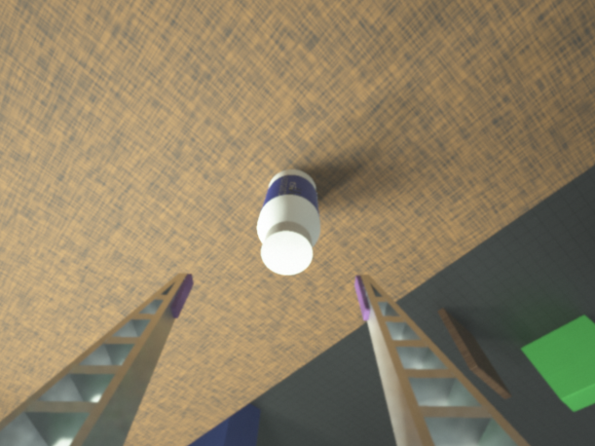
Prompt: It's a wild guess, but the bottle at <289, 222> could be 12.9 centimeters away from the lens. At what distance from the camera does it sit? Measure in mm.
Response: I'd say 181 mm.

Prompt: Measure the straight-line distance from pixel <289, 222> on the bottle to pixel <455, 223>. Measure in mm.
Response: Somewhere around 177 mm.

